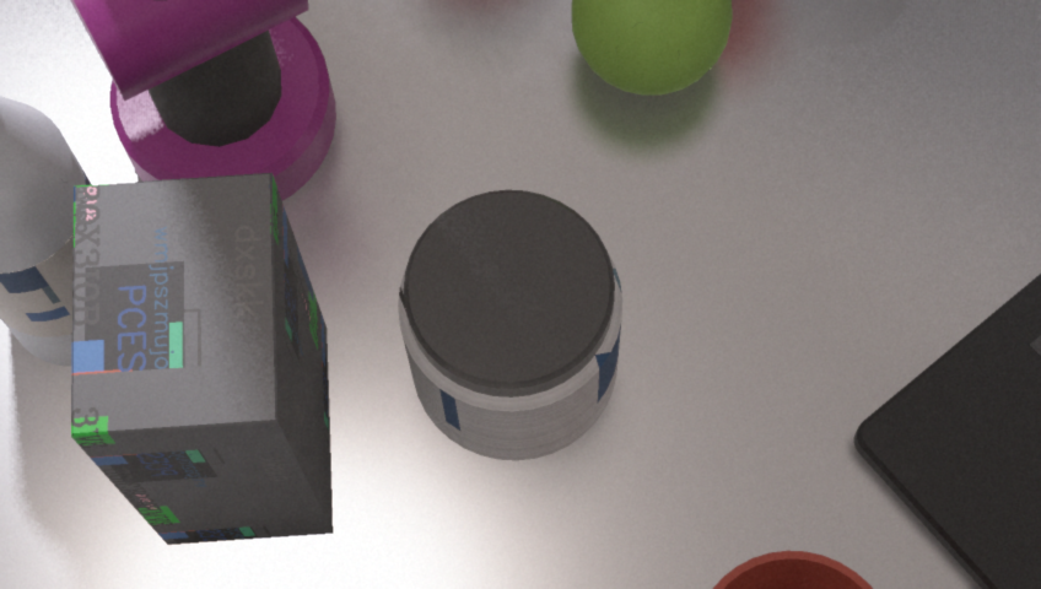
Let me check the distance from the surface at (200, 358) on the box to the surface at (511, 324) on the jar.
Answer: 0.129 m
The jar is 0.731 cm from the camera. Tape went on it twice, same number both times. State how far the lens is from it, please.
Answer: I think there's been a mix-up: it looks like 0.731 m, not 0.731 cm.
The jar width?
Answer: 0.084 m
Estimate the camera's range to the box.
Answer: 0.654 m
